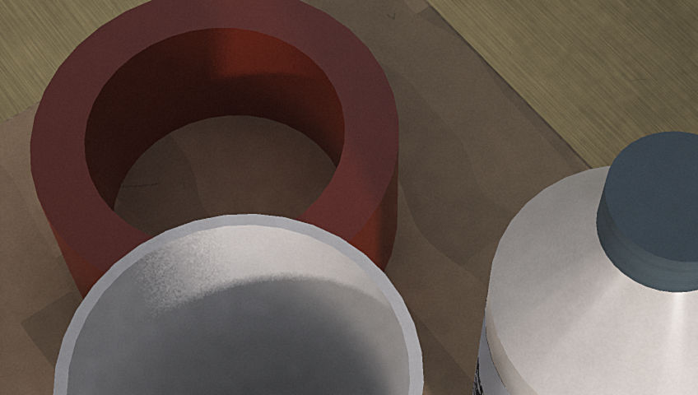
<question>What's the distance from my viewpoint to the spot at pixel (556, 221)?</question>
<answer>299 mm</answer>
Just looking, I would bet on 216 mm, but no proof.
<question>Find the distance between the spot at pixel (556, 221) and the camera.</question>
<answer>299 mm</answer>
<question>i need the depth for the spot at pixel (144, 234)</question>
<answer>379 mm</answer>
